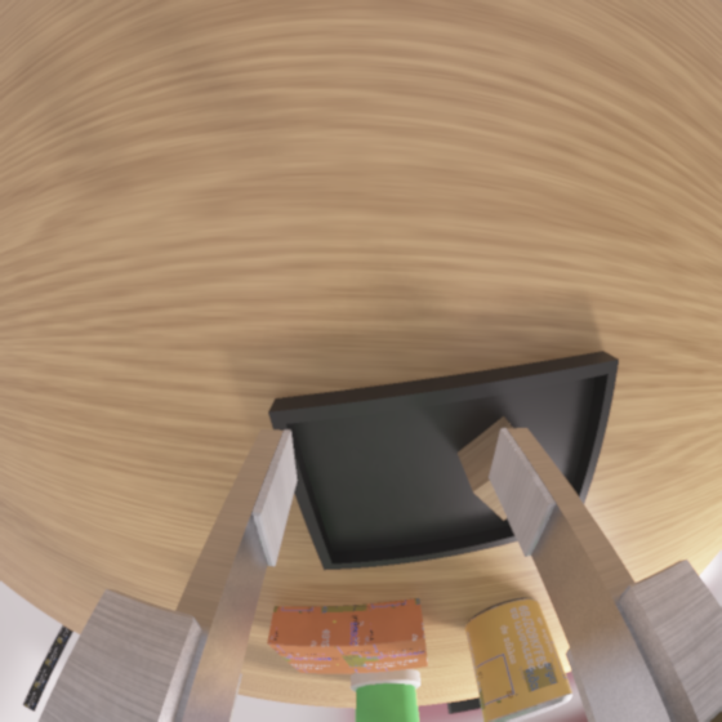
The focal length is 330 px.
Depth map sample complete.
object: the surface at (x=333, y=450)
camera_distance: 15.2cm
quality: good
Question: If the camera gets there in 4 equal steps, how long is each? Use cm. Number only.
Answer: 3.8

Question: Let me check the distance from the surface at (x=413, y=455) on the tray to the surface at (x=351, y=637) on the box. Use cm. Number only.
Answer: 16.1

